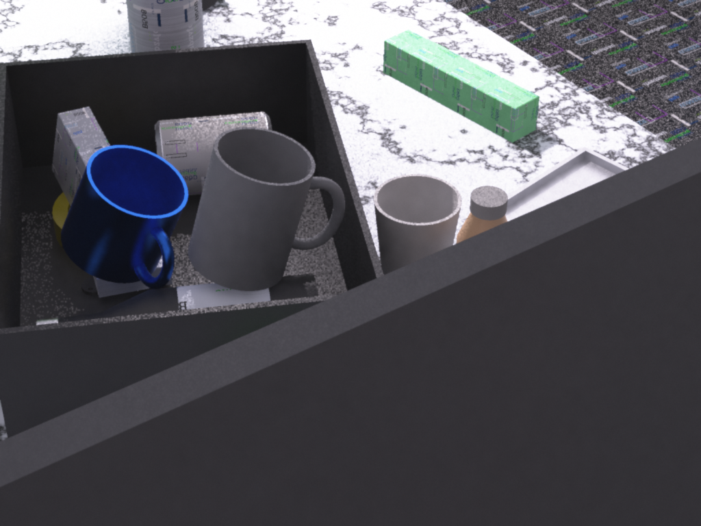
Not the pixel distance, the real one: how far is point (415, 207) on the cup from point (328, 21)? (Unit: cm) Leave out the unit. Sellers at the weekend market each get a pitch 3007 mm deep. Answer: 48.6
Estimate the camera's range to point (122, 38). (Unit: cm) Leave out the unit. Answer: 161.7
